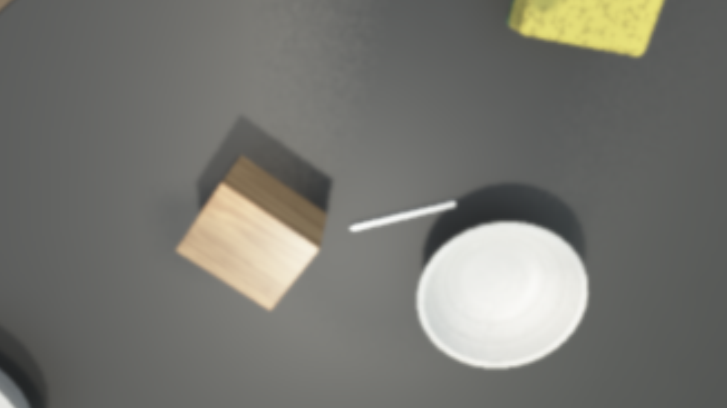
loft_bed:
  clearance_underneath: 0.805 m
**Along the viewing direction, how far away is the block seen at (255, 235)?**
0.316 m

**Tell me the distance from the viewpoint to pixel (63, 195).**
0.363 m

